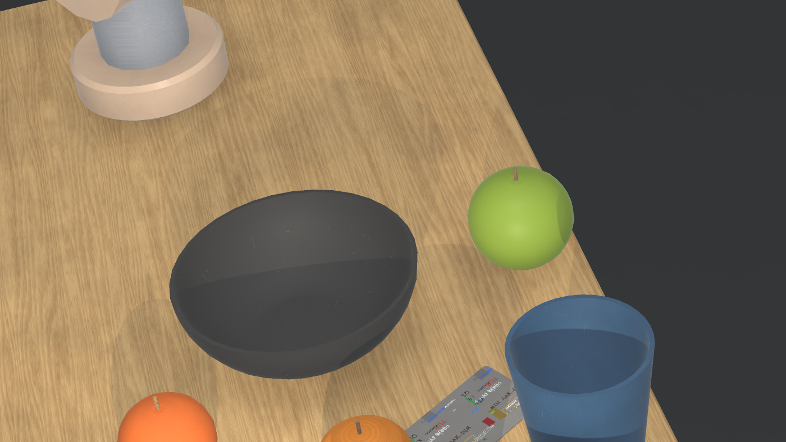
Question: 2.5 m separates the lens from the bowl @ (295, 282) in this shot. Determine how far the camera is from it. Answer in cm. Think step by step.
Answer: Distance ≈ 250.0 cm (from the question)
No estimate is needed, so the answer is 250.0 cm.
